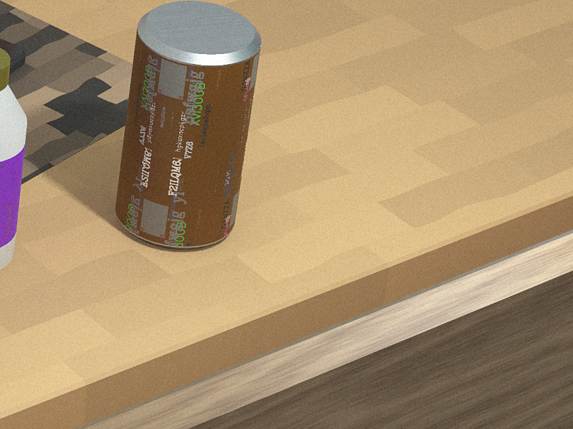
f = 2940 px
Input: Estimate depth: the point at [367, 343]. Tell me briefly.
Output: Roughly 1135 mm.
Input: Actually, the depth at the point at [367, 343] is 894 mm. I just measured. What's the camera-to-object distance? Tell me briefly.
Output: It's 894 mm, as stated.
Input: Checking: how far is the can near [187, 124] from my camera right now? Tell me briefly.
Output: The depth is 1216 mm.
